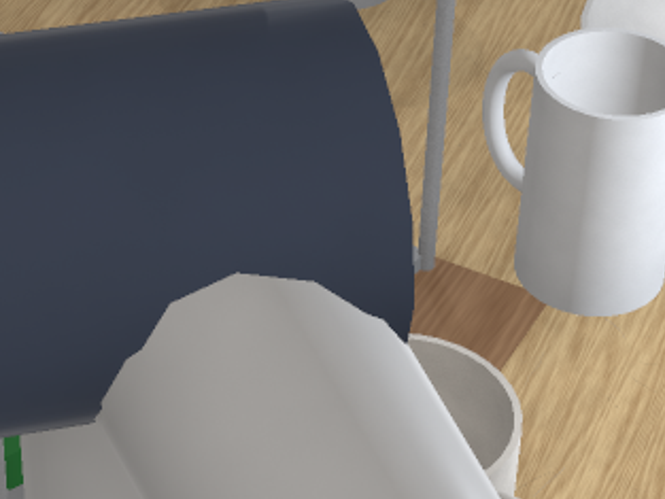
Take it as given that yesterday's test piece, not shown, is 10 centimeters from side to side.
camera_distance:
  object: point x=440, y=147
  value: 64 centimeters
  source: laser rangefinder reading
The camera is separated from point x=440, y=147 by 64 centimeters.
